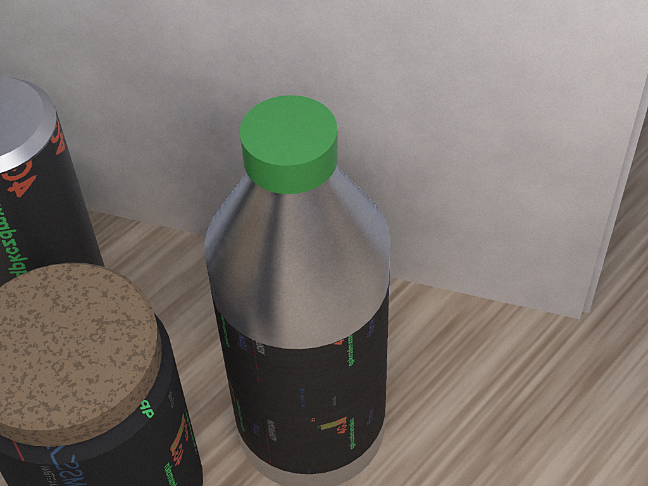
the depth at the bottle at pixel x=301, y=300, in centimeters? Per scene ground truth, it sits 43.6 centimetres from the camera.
43.6 centimetres.
